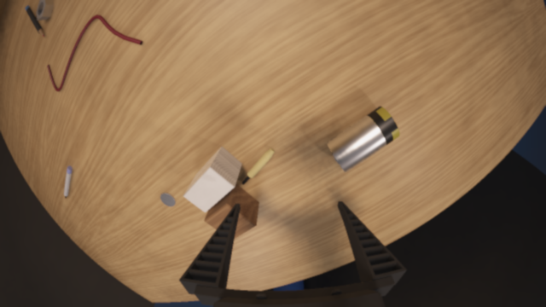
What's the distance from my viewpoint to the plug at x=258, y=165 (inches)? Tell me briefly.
About 7.6 inches.
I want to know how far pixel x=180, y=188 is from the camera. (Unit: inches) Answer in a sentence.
It's 8.7 inches away.
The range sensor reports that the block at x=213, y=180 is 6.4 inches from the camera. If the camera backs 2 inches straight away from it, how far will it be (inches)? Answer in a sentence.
Going by the figure you gave, it's 8.4 inches.
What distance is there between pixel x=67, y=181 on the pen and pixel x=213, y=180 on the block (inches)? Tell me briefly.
Straight line: 12.5 inches.
